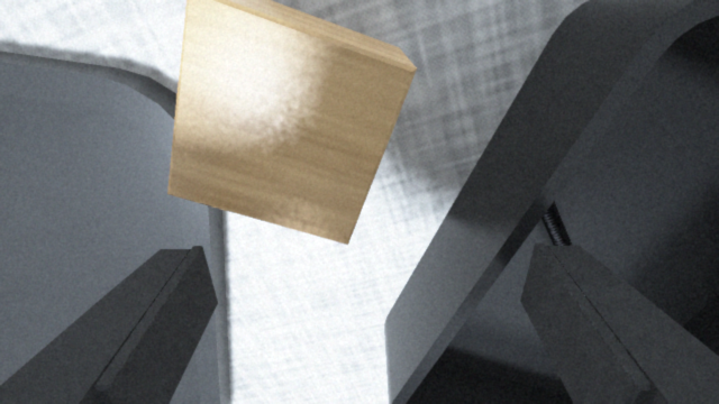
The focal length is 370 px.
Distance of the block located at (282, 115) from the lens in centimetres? approx. 6.3 cm
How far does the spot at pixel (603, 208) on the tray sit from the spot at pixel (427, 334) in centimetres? approx. 6.5 cm
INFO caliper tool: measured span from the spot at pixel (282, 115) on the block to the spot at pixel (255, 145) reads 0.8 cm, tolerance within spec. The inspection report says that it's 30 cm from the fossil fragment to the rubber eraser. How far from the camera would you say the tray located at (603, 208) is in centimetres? approx. 11.3 cm
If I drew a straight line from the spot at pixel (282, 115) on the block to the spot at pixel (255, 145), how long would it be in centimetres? 0.8 cm
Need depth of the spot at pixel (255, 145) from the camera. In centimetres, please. approx. 6.8 cm
